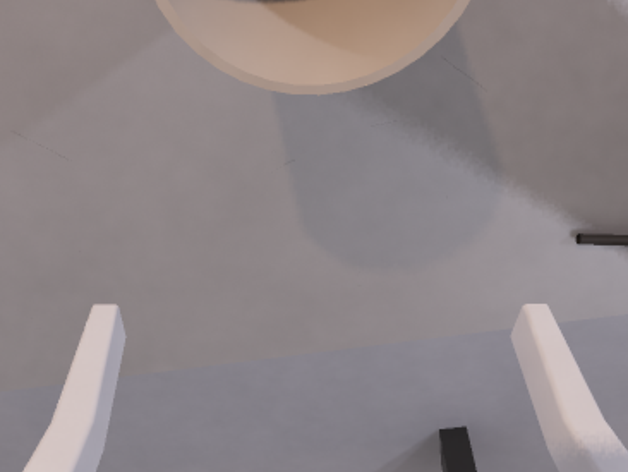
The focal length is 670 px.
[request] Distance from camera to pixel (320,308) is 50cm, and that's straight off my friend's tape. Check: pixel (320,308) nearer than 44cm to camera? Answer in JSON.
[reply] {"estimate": false}
